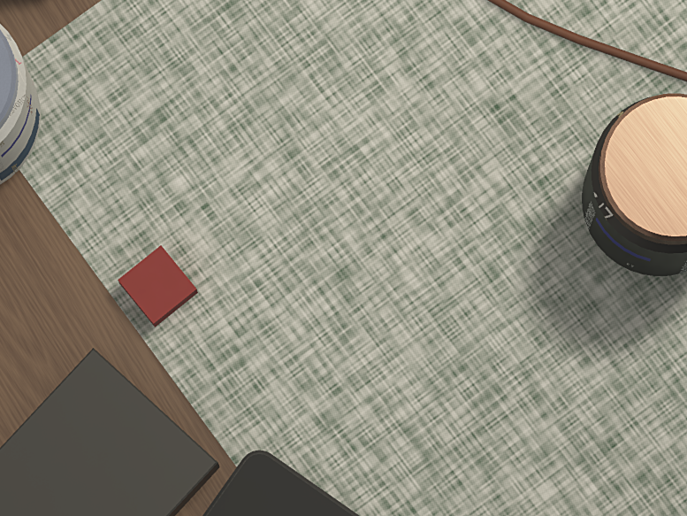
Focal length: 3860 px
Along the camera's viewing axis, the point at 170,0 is 1.9 meters out.
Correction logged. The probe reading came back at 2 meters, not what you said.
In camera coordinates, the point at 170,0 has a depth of 2 meters.
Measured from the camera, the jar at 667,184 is 1.9 meters away.
